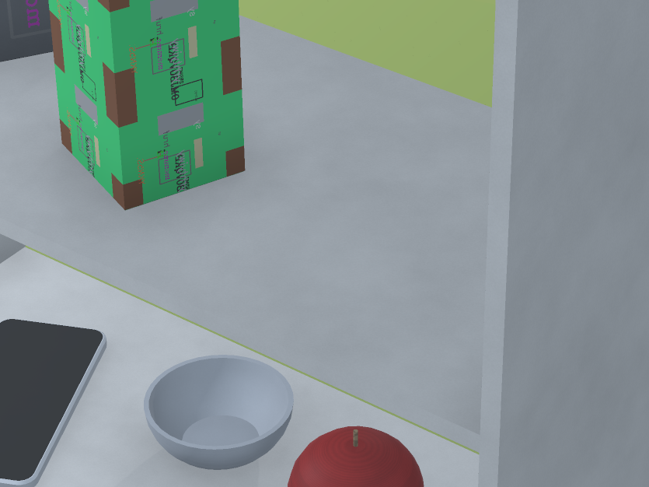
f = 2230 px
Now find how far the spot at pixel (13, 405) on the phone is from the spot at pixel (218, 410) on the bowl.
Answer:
12.2 centimeters
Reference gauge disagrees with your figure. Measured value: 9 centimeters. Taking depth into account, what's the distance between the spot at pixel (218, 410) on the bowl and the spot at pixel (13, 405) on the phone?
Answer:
9 centimeters
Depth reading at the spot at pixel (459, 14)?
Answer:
120.1 centimeters
